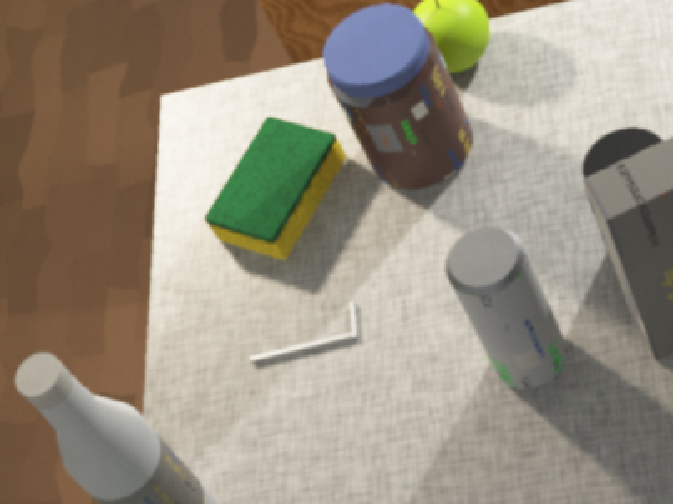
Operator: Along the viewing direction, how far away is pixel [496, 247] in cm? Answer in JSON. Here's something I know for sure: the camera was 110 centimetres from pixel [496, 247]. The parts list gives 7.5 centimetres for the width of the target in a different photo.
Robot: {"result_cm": 110}
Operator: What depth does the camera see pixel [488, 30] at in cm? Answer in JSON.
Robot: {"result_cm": 134.5}
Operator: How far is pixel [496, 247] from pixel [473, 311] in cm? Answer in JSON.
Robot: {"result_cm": 4.5}
